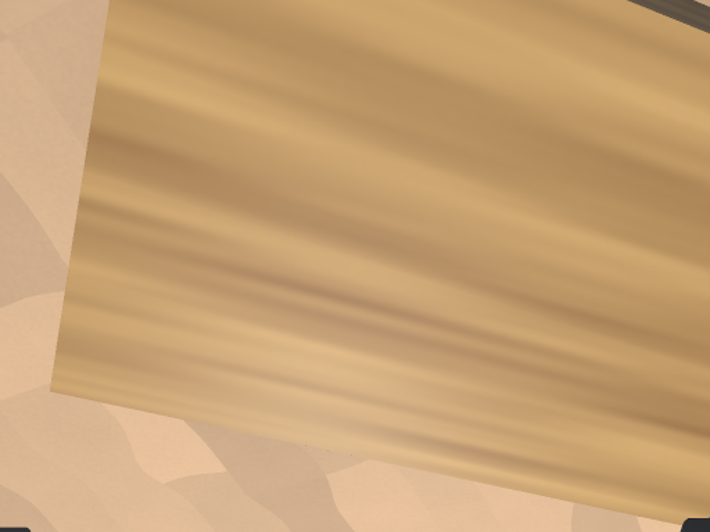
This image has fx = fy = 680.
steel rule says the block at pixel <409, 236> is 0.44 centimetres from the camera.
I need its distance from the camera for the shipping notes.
That 0.44 centimetres doesn't fit this picture. I'd estimate 6.5 centimetres.
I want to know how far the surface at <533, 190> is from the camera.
6.3 centimetres.
